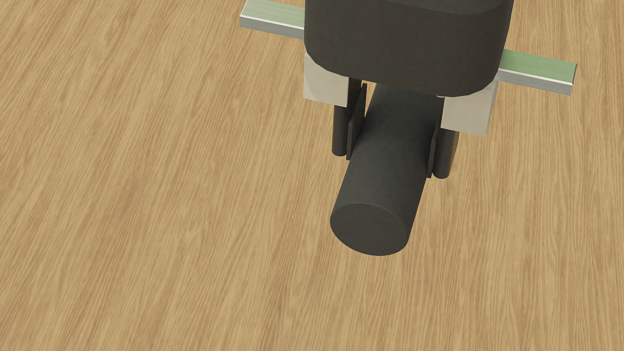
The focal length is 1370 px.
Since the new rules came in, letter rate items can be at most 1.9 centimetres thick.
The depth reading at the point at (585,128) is 241.2 centimetres.
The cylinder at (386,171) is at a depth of 49.9 centimetres.
